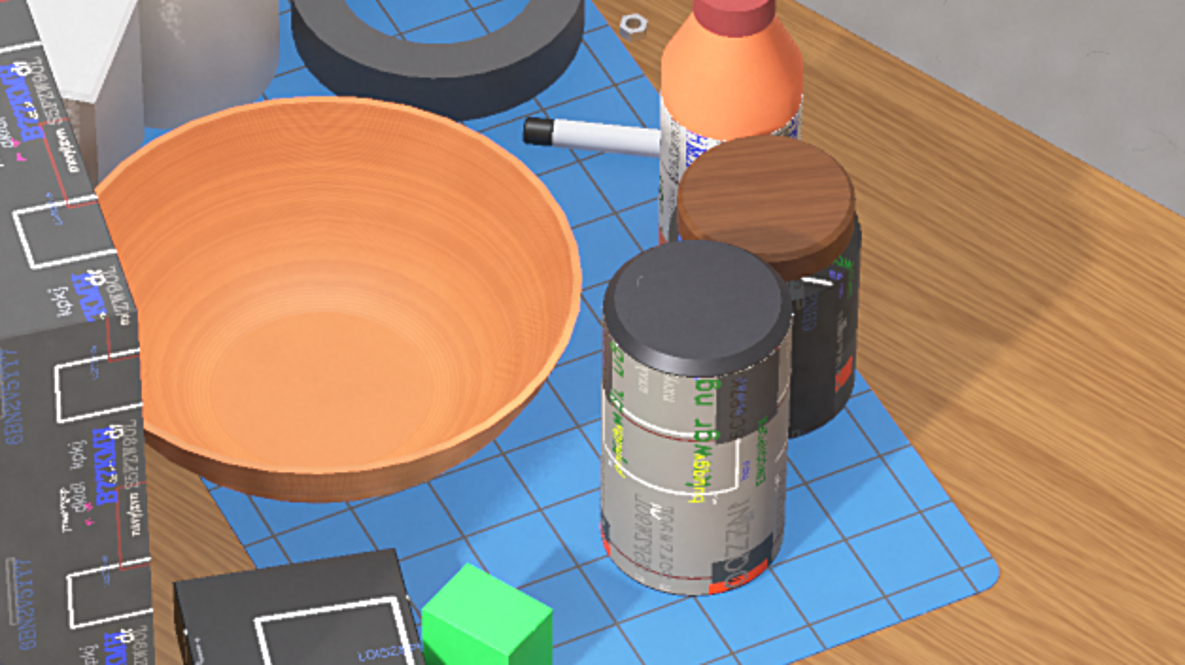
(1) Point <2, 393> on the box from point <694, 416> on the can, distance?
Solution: approx. 0.3 metres
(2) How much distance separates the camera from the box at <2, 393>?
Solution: approx. 2.47 metres
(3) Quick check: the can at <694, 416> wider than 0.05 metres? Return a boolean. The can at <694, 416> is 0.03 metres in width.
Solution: false
